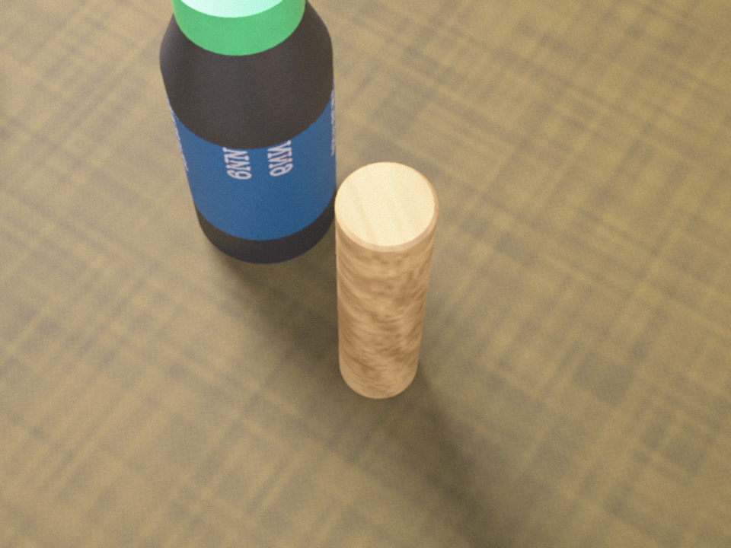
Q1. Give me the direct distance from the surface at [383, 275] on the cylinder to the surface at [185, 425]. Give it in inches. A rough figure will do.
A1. 4

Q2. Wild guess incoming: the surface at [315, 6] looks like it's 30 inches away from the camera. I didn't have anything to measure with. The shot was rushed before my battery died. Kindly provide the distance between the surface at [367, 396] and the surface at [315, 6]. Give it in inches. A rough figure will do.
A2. 5

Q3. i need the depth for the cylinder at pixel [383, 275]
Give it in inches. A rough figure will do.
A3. 10

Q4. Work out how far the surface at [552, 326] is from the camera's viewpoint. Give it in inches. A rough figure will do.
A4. 13

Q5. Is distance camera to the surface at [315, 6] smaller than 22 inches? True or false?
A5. true

